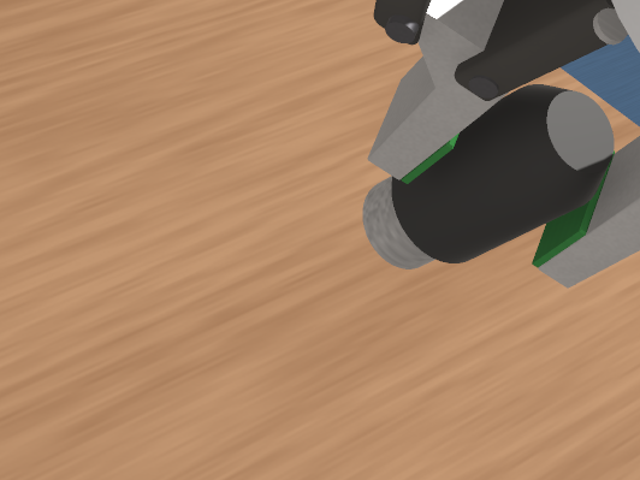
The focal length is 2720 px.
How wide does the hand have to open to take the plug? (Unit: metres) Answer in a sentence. Width-wise, the plug comes in at 0.019 m.
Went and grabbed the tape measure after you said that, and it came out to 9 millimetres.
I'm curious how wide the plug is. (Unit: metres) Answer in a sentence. Measured across, the plug comes to 0.009 m.
